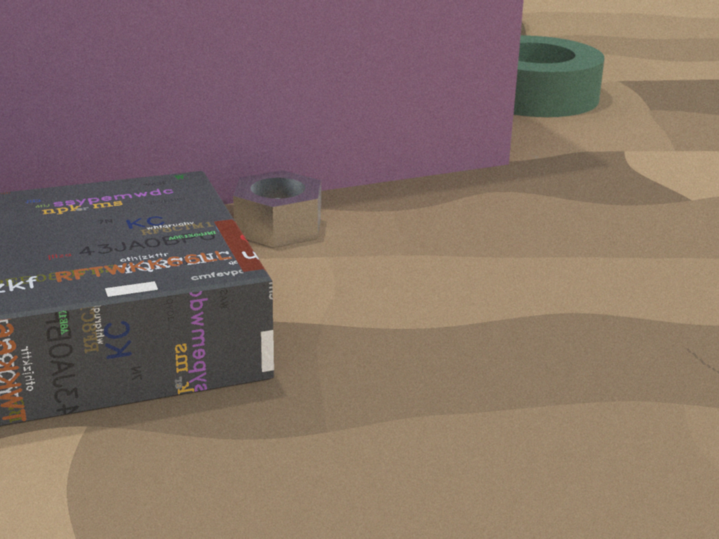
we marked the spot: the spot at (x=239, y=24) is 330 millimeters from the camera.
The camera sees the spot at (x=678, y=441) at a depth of 242 millimeters.
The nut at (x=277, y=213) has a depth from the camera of 321 millimeters.
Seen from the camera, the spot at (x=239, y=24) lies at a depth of 330 millimeters.
